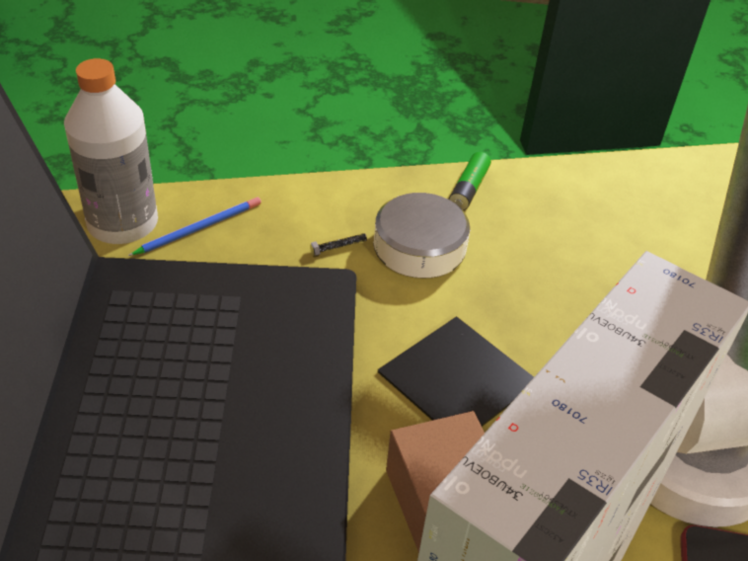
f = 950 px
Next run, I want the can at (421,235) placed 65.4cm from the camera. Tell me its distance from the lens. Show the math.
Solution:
Actual size ≈ 8.2 cm
Edge pixels: (374, 235), (468, 235)
Size in the image = 468 - 374 = 94 px
Depth = focal length · actual size / size in the image = 950 · 8.2 / 94 = 82.9 cm
